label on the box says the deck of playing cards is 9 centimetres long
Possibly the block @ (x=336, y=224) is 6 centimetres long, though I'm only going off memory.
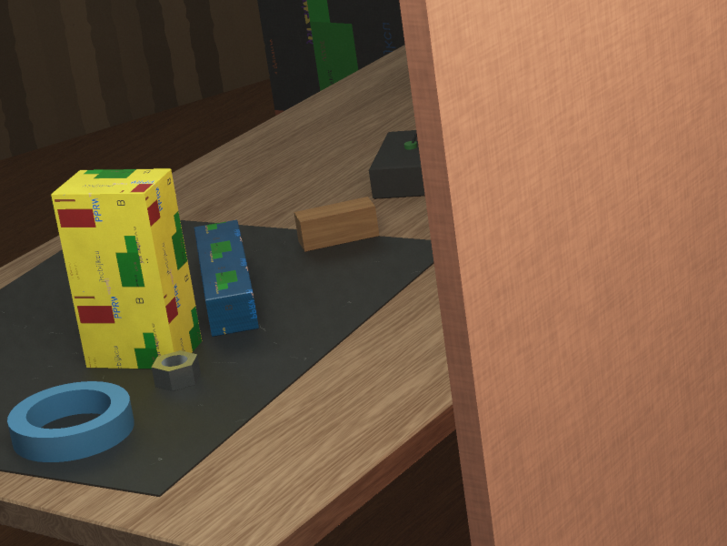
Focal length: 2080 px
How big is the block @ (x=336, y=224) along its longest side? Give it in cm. 8 centimetres
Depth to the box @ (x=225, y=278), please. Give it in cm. 203 centimetres
